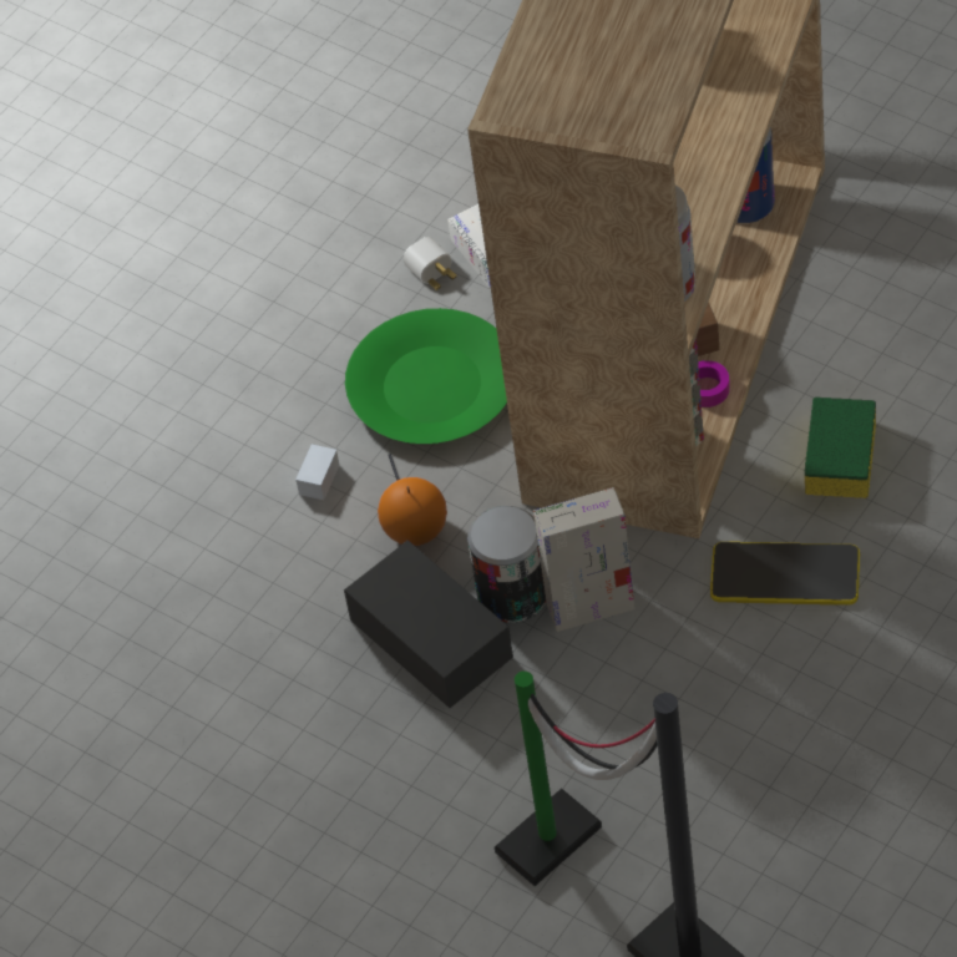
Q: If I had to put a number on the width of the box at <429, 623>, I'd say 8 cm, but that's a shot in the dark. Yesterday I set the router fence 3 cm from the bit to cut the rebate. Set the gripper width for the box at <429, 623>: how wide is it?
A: My estimate is 10 cm.
